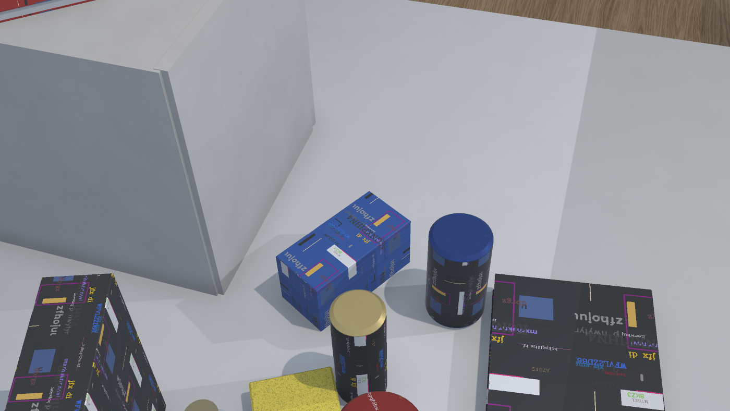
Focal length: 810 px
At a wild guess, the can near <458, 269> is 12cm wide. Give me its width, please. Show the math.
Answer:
Distance from the camera ≈ 83.2 cm
Edges: (427, 267), (488, 273)
Apparent size = √((488 − 427)² + (273 − 267)²) = 61 px
Physical size = distance from the camera × apparent size / focal length = 83.2 × 61 / 810 = 6.3 cm
